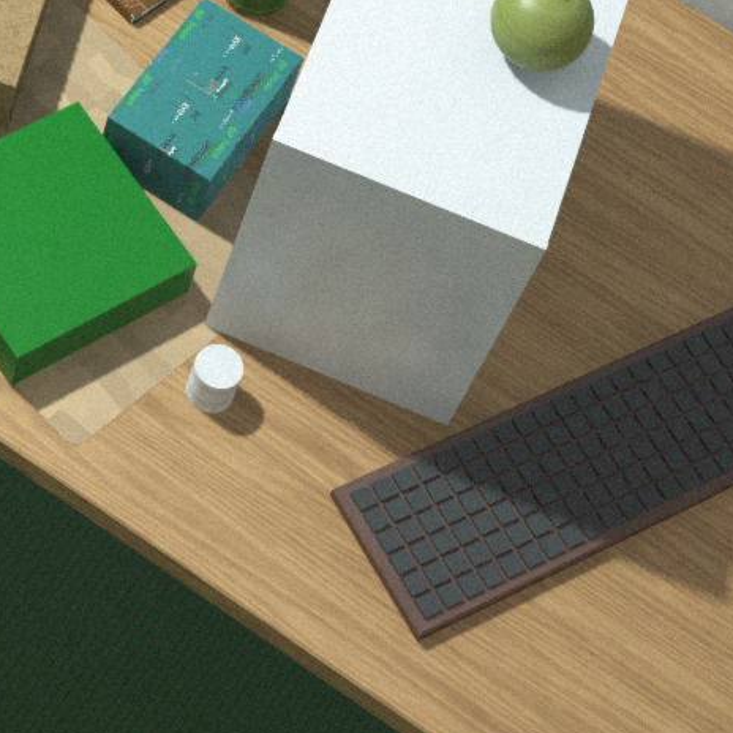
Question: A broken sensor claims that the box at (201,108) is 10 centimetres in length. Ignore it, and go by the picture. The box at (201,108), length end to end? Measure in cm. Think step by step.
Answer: Depth ≈ 217.3 cm
Endpoints: (140, 184), (257, 29)
Size in the image = √((257 - 140)² + (184 - 29)²) = 194 px
Focal length ≈ 2640 px
Actual size = depth × size in the image / focal length = 217.3 × 194 / 2640 = 16.0 cm
